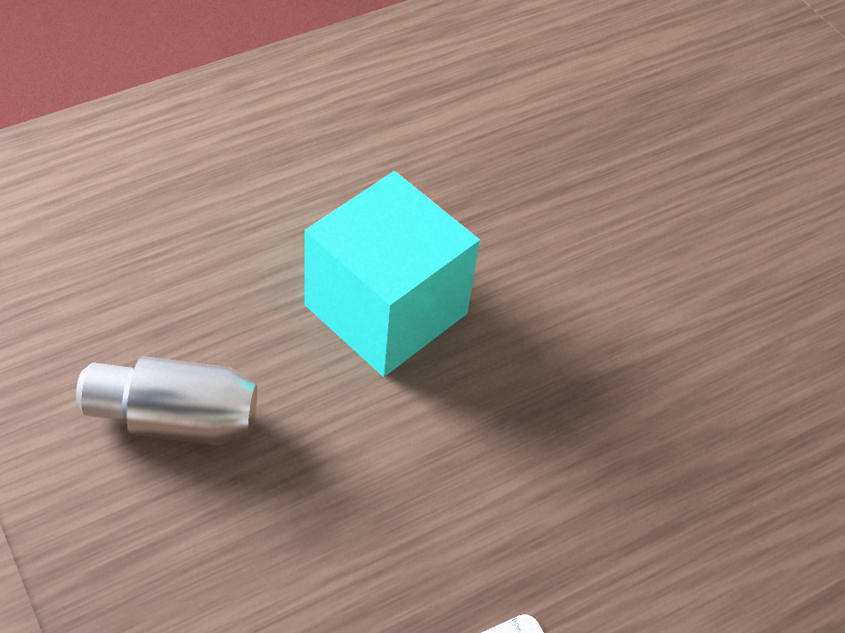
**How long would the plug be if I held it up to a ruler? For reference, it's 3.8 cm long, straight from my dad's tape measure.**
3.8 cm

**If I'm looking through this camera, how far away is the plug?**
25.8 cm

